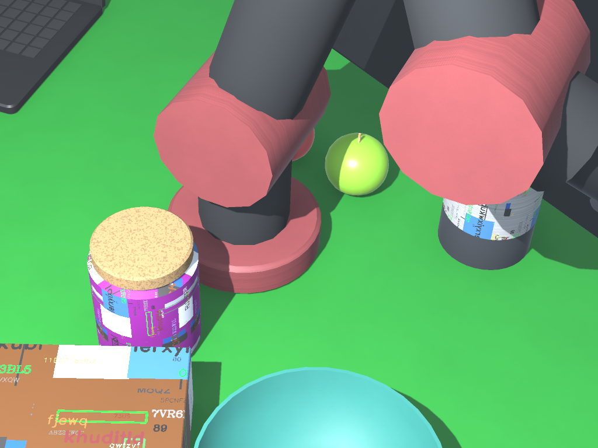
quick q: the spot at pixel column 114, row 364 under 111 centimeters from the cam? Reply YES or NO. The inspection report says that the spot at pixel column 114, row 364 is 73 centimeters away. YES
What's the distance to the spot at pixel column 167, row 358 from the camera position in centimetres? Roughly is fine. 74
